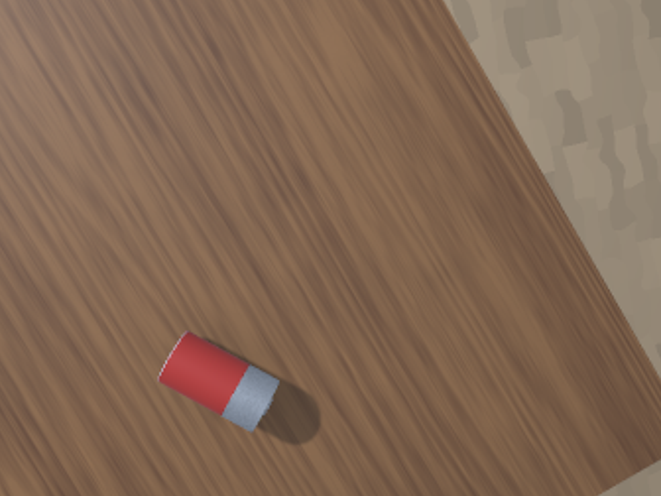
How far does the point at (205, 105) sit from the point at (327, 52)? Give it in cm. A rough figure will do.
The Euclidean distance from the point at (327, 52) to the point at (205, 105) measures 8 cm.
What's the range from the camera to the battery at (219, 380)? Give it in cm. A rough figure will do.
Along the camera's viewing axis, the battery at (219, 380) is 37 cm out.
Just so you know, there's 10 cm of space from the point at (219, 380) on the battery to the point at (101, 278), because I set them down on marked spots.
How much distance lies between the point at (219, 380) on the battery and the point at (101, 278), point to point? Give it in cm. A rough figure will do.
In the real scene, the point at (219, 380) on the battery and the point at (101, 278) are separated by 10 cm, point to point.
